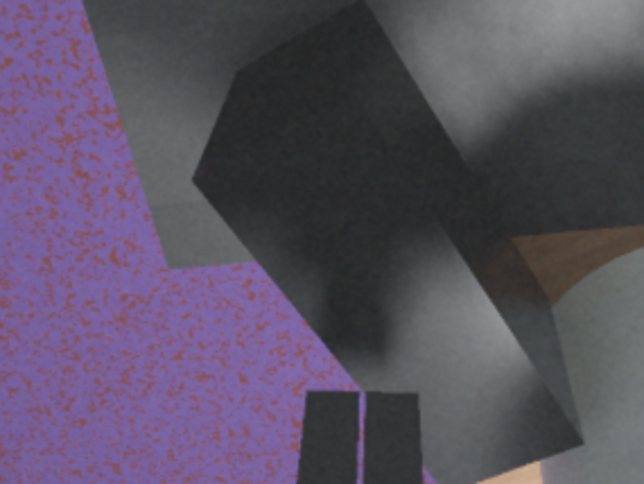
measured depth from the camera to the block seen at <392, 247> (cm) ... 13.6
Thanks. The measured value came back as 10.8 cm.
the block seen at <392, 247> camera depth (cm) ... 10.8
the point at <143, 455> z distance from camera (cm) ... 100.1
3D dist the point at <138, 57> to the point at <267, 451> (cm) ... 89.1
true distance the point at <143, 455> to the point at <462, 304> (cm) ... 94.9
